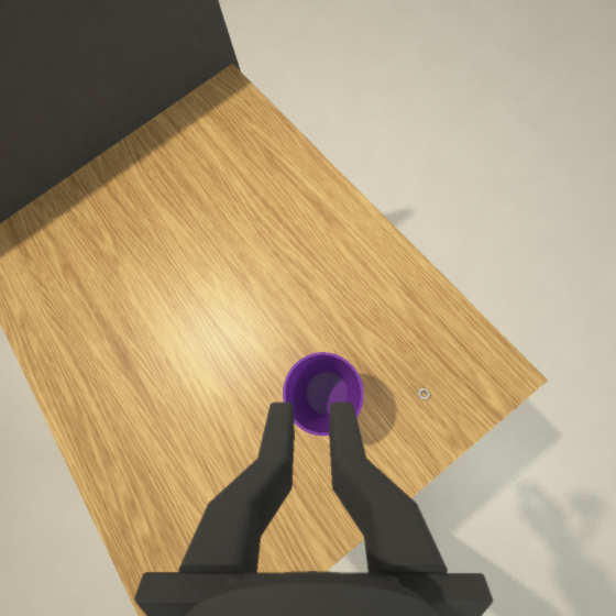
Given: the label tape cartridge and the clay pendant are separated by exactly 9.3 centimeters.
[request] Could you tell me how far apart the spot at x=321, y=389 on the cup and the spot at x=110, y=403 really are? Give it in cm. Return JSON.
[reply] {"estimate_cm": 29.9}
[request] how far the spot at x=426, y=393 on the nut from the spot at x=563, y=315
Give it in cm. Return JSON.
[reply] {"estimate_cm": 103.6}
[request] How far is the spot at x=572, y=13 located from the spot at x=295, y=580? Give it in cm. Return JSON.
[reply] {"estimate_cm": 229.4}
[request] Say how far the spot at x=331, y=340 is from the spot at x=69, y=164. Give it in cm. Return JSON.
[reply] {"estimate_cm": 53.9}
